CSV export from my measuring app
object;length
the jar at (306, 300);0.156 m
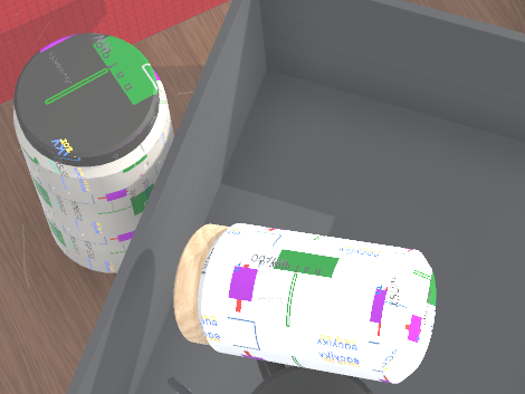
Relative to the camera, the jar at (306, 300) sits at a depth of 1.117 m.
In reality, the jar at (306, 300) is 0.079 m wide.
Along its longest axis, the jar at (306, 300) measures 0.156 m.
